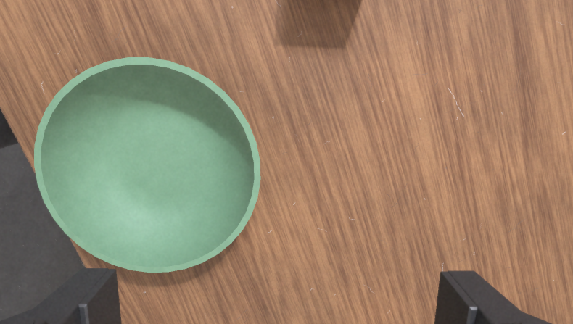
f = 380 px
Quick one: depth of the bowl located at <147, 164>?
197 millimeters
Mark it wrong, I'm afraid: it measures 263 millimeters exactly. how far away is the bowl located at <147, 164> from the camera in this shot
263 millimeters
